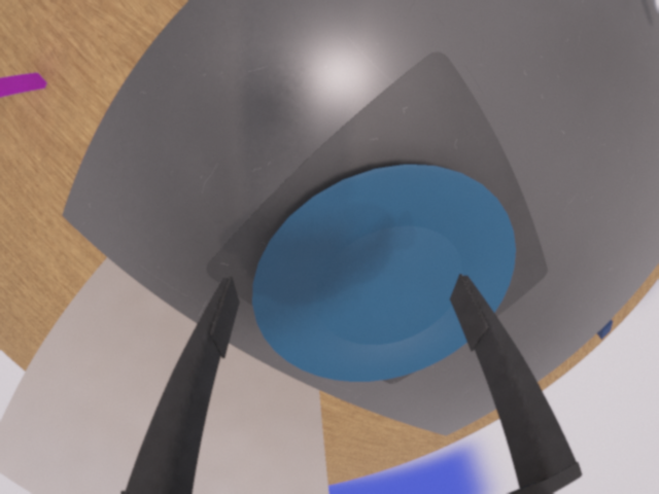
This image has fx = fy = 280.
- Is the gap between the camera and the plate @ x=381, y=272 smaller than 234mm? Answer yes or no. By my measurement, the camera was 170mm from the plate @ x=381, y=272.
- yes
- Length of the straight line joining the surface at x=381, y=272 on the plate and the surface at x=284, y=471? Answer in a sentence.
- I get 509mm.
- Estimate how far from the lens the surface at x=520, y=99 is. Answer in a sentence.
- The camera is 121mm from the surface at x=520, y=99.
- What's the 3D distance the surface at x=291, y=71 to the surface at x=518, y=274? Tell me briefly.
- Straight line: 215mm.
